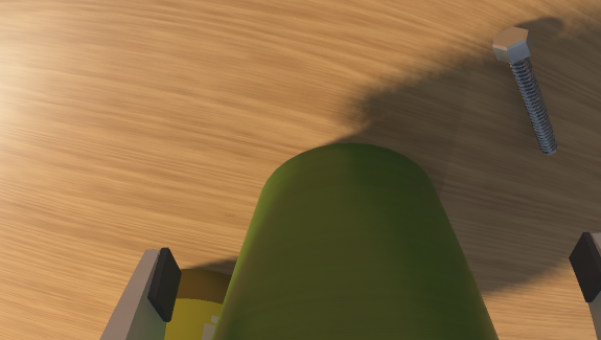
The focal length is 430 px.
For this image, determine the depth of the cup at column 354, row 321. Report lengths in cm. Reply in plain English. Roughly 7.6 cm.
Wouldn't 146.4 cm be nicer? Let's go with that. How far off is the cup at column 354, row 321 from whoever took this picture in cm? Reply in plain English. The camera is 7.6 cm from the cup at column 354, row 321.
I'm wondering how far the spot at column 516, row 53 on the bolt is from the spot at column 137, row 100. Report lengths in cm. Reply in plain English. About 10.5 cm, straight-line.
